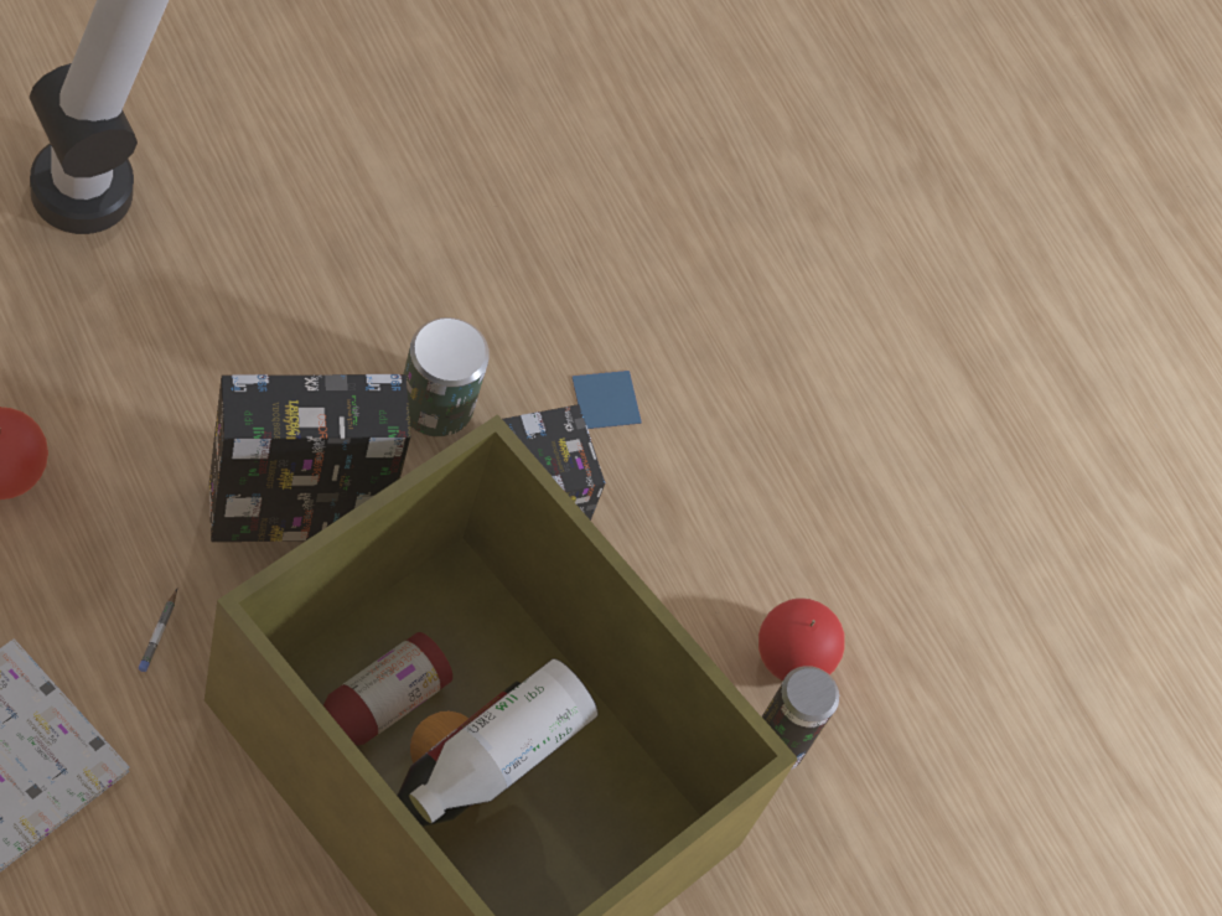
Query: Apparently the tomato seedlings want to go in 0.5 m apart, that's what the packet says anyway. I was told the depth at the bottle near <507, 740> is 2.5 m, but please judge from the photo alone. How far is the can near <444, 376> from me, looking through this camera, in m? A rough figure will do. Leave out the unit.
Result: 2.5
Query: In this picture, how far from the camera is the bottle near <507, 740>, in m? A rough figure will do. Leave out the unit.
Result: 2.2
